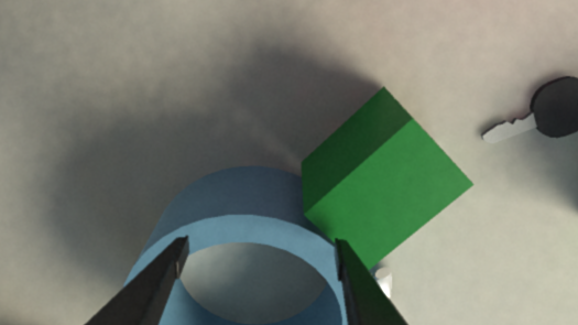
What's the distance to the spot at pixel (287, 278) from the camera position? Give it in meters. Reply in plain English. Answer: It's about 0.237 m away.
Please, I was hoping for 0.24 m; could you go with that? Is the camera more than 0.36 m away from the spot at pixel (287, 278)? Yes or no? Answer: no
